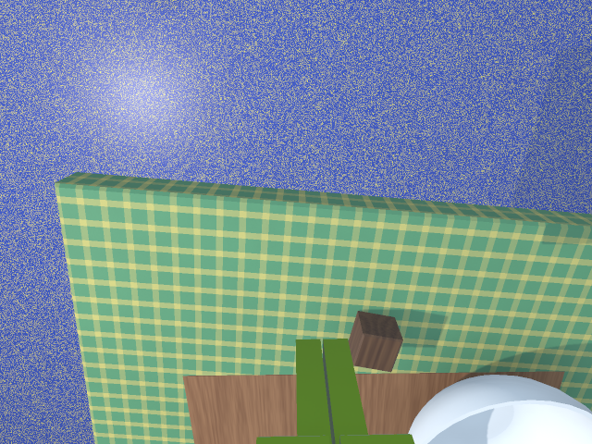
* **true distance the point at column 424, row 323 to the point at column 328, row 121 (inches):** 27.4
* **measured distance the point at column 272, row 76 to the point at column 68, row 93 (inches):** 18.2
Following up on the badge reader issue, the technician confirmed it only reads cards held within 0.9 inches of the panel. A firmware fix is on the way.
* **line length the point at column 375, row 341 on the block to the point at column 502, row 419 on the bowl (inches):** 5.5
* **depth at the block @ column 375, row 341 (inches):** 9.5
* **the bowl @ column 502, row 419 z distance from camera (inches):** 11.5
